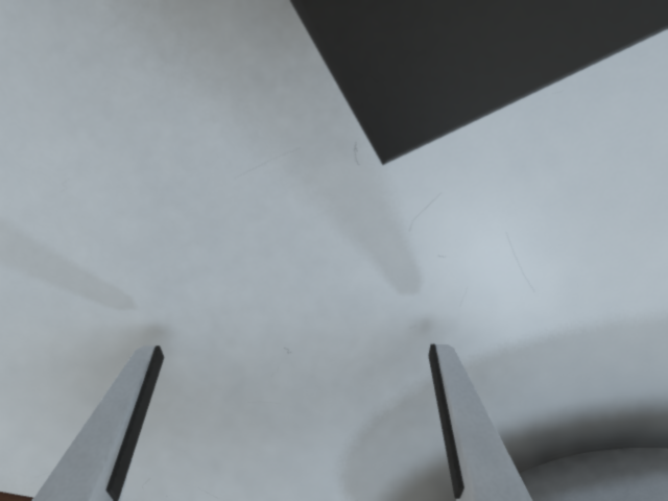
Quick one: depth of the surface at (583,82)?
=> The camera is 8.8 centimeters from the surface at (583,82).
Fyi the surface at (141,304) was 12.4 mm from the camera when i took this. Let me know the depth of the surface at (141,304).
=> It looks closer to 12.4 centimeters, so I'd double-check that 12.4 mm.
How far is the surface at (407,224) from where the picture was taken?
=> 10.9 centimeters from the camera.
